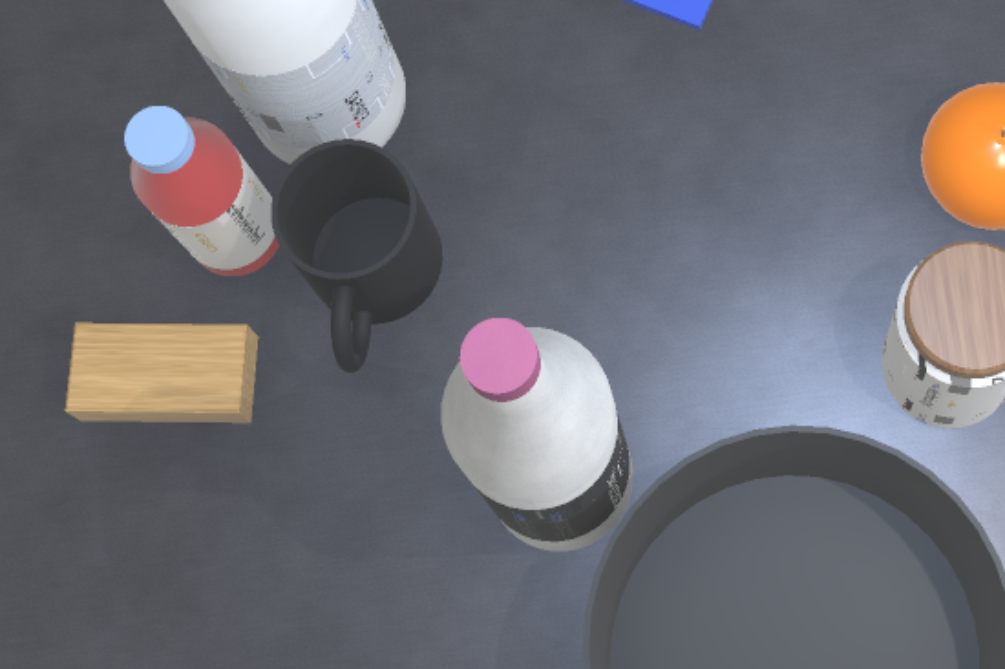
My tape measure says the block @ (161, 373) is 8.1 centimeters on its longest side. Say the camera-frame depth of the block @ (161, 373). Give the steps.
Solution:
Physical span = 8.1 cm (as stated)
Opposite edges: (70, 372), (254, 372)
Span in the image = 254 - 70 = 184 px
Focal length: about 2080 px
Distance from the camera = focal length * physical span / span in the image = 2080 * 8.1 / 184 = 91.6 cm
